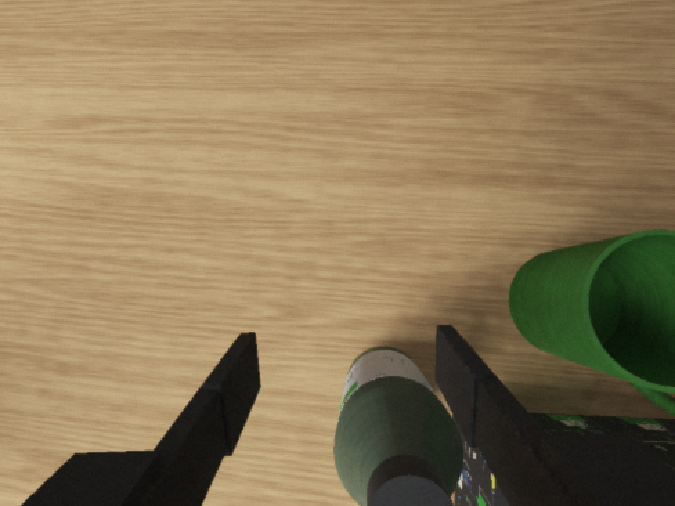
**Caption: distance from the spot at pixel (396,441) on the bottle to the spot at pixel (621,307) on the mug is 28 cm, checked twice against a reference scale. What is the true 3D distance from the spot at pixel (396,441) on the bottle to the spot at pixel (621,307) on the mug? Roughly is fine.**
I get 28 cm.

